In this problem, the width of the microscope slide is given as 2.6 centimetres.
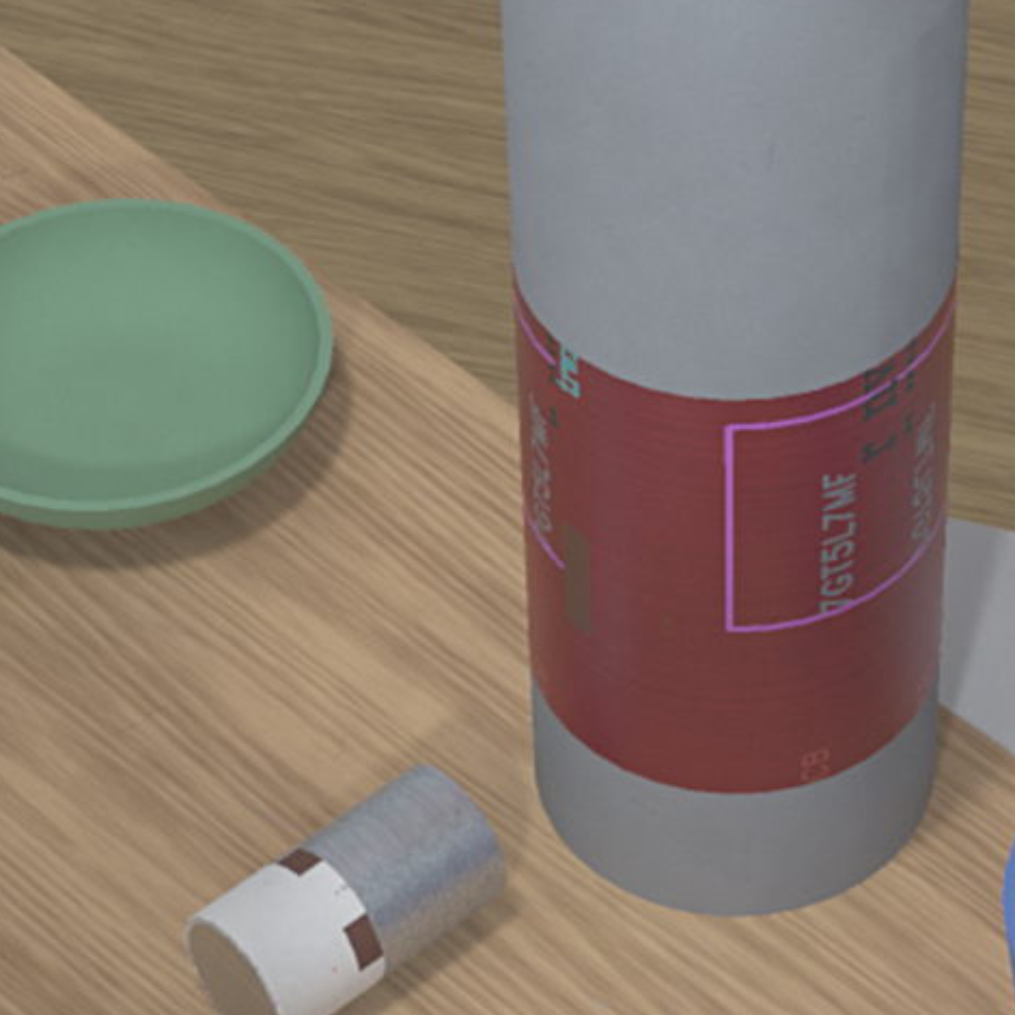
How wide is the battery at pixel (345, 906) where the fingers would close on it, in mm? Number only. 32
